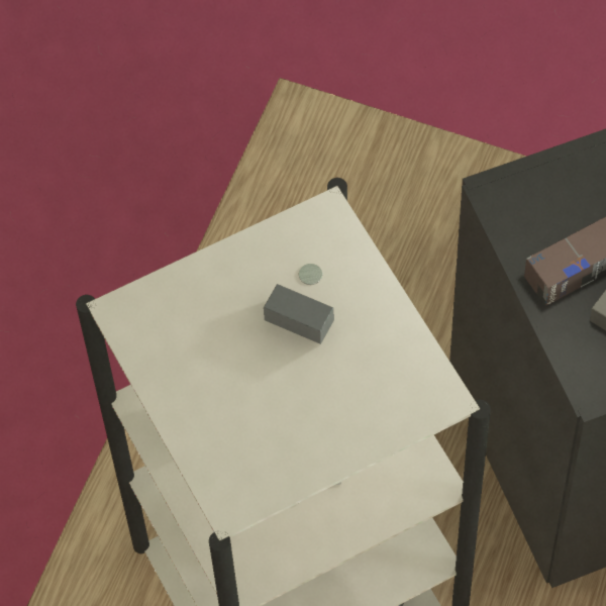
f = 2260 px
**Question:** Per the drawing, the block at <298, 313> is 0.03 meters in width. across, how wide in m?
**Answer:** 0.03

